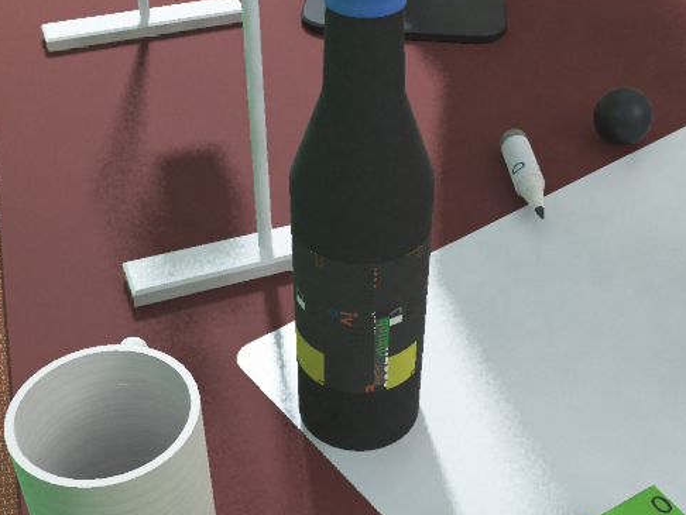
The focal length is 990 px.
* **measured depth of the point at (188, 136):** 27 inches
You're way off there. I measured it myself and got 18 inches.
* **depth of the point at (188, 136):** 18 inches
